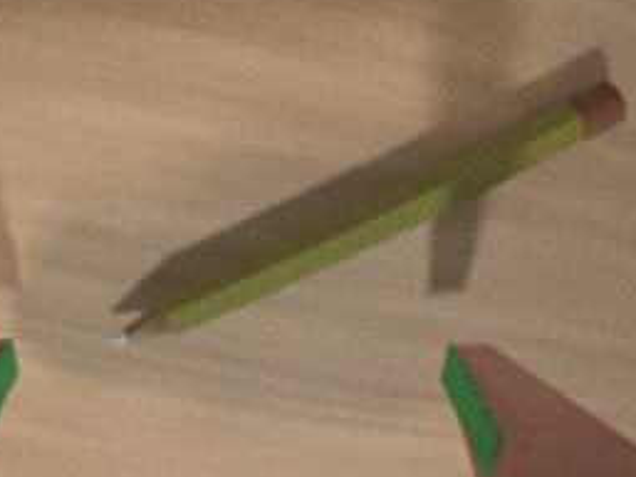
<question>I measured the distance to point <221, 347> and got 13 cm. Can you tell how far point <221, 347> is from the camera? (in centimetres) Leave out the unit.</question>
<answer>13</answer>
